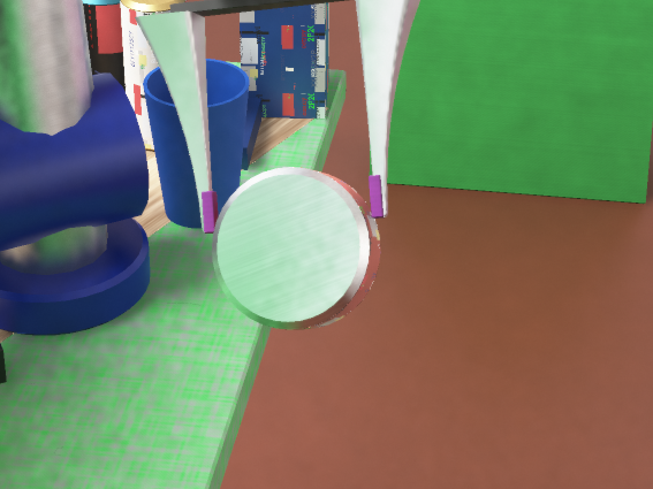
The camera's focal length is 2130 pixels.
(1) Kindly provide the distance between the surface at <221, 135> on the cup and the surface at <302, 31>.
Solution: ~7.4in
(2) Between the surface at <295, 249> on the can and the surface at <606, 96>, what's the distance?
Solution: ~91.2in
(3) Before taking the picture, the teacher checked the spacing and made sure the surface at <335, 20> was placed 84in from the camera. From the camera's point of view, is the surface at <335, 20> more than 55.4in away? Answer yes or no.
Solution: yes
